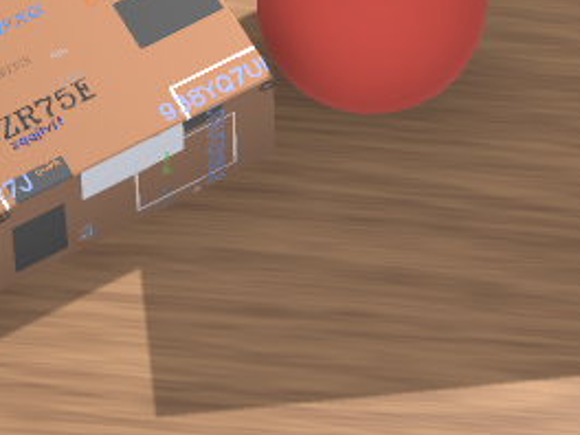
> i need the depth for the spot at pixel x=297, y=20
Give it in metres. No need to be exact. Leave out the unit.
1.7
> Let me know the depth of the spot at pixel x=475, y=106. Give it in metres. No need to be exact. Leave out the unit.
1.8
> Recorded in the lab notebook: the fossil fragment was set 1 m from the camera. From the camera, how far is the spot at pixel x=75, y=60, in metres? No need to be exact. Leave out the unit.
1.7
